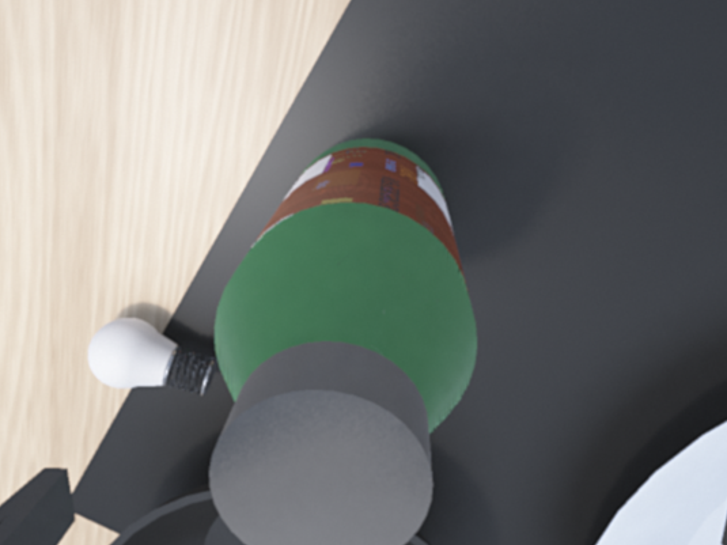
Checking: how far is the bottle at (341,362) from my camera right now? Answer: It's roughly 8.6 centimeters from the lens.
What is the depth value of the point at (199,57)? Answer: Approximately 18.9 centimeters.
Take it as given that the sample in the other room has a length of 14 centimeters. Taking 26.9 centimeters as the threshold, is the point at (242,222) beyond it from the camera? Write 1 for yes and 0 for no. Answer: 0
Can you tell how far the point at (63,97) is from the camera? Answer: 19.6 centimeters from the camera.
